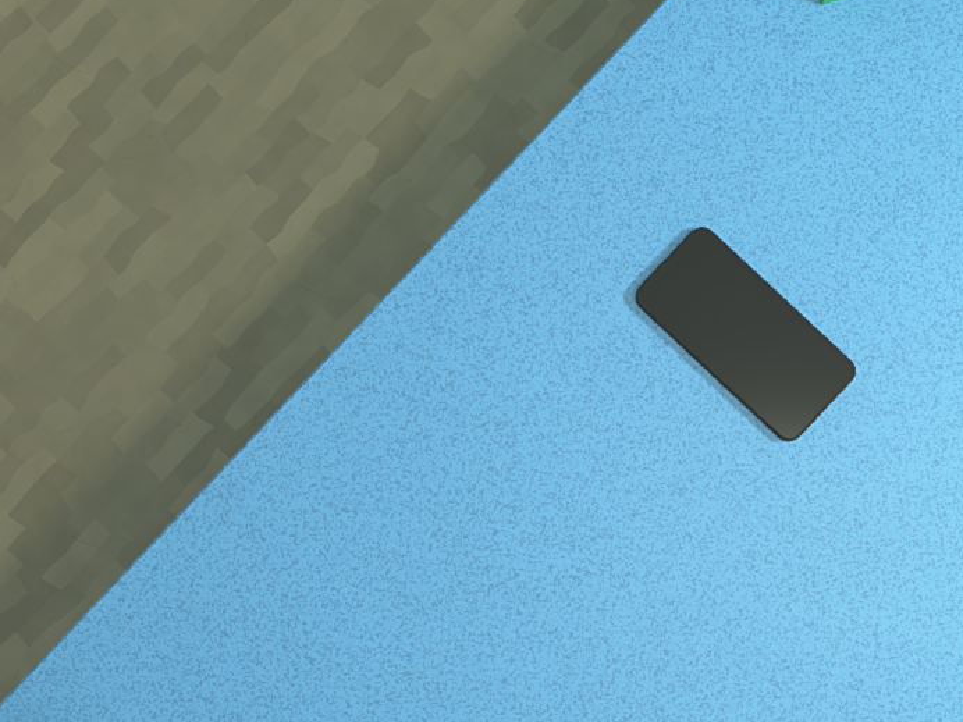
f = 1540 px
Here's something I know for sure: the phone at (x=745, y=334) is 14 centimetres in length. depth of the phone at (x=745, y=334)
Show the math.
True size = 14.0 cm (given)
Opposite edges: (666, 259), (824, 408)
Size in pixels = √((824 - 666)² + (408 - 259)²) = 217 px
Depth = focal length × true size / size in pixels = 1540 × 14.0 / 217 = 99.4 cm
